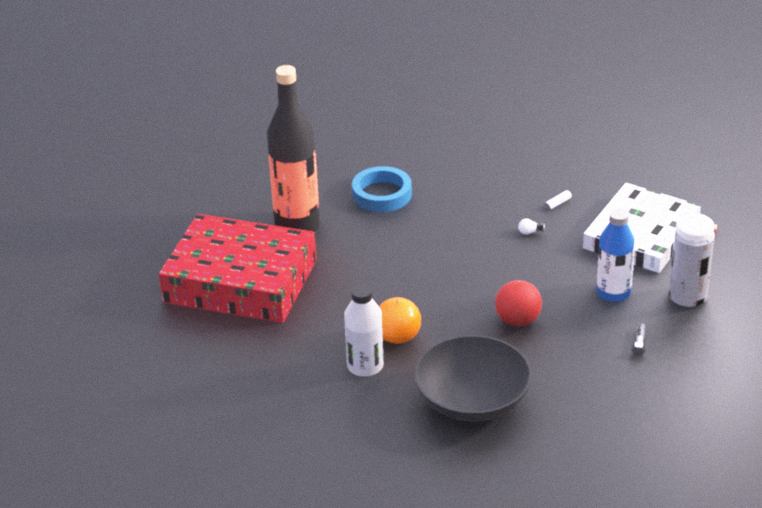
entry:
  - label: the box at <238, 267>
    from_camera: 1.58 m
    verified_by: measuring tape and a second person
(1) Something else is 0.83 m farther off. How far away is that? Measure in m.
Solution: 2.41 m.
